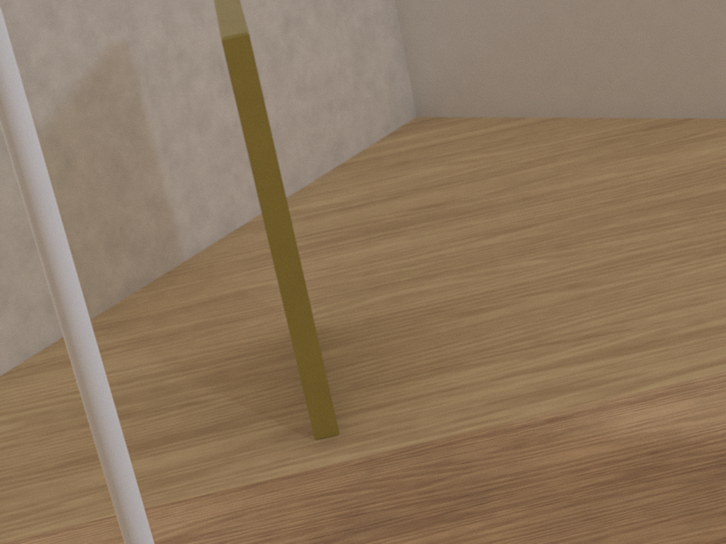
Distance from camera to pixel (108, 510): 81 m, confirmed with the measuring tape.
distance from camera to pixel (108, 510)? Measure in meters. That 81 m doesn't fit this picture. I'd estimate 2.647 m.
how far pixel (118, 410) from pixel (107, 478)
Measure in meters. I get 2.599 m.
